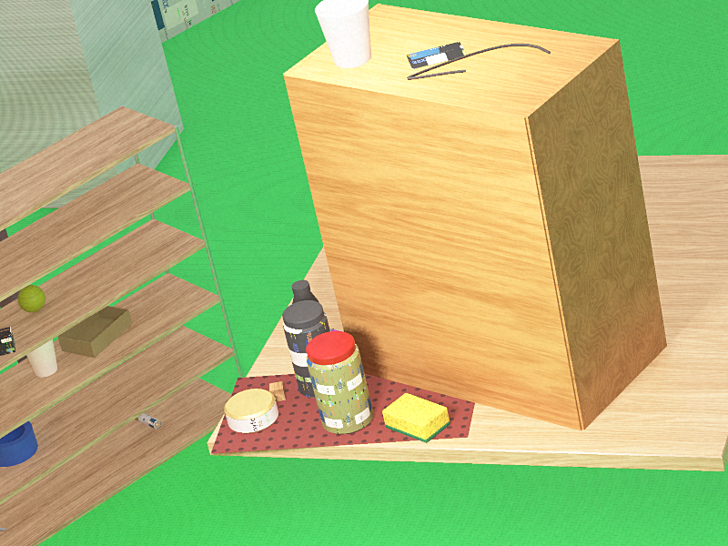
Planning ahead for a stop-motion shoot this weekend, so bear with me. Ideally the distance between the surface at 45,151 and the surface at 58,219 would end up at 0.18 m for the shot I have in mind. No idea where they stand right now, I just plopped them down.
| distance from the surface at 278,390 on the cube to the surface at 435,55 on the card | 0.65 m |
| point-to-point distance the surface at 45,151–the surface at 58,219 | 0.15 m |
